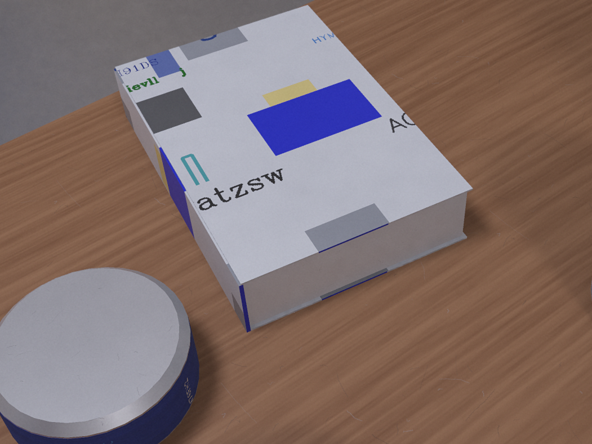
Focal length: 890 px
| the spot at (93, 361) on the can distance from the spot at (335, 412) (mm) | 103 |
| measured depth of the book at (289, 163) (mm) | 436 |
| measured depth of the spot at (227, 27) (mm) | 2023 |
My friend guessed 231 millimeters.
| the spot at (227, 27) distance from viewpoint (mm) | 2023 |
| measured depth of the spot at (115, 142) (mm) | 507 |
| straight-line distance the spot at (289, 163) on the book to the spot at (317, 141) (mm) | 21 |
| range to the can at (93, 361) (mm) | 364 |
